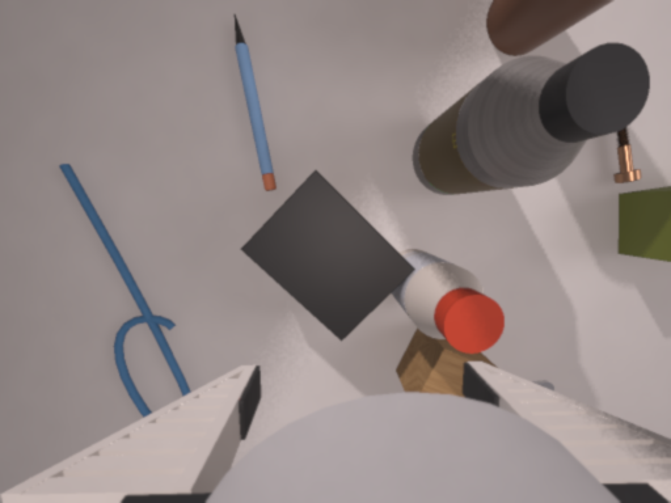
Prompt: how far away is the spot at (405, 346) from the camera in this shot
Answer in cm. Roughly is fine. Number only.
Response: 25

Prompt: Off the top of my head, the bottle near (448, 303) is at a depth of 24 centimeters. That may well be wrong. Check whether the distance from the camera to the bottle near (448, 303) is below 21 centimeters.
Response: Yes.

